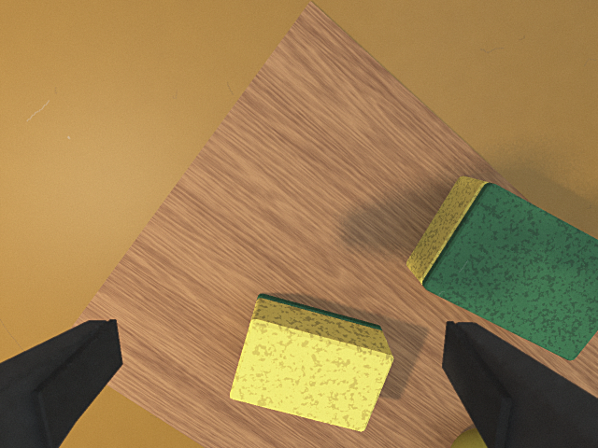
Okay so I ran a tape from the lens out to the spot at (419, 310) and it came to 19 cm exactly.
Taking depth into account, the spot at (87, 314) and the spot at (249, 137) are 13 cm apart.
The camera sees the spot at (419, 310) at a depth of 19 cm.
